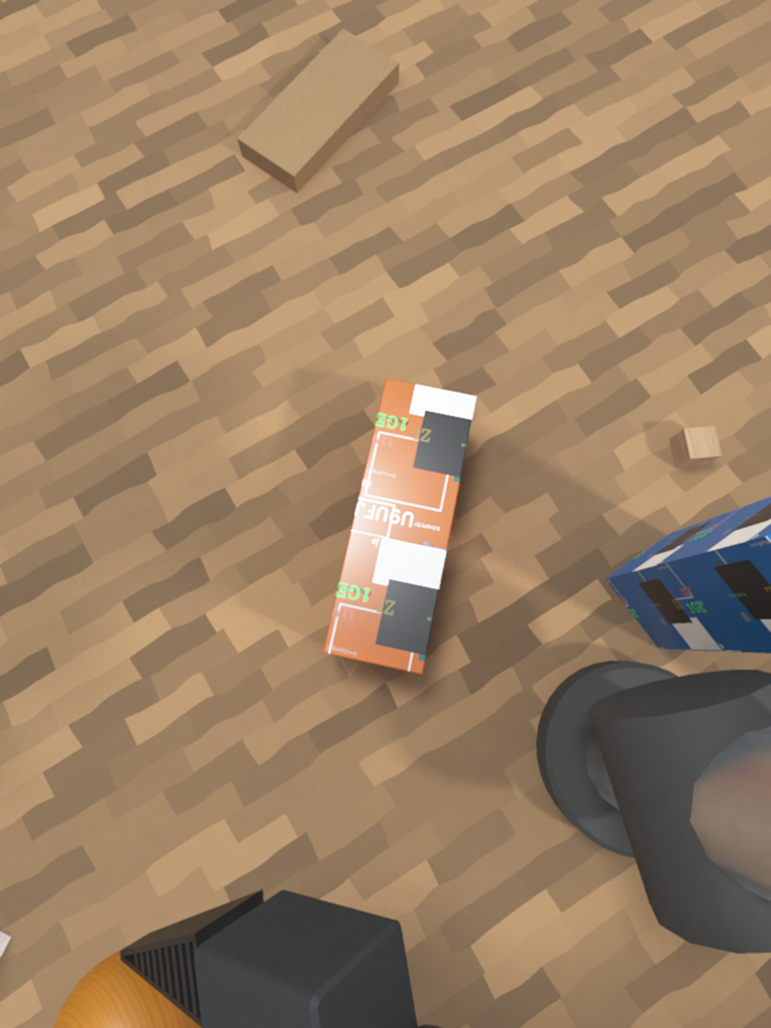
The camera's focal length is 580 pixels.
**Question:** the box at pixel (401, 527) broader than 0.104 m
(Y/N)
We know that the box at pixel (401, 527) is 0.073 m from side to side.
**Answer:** N

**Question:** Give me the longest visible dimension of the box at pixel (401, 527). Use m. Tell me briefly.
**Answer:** 0.22 m.

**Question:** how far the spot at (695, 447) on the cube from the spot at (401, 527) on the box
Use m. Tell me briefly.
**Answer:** 0.283 m

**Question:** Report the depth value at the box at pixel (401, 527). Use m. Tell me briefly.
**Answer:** 0.443 m.

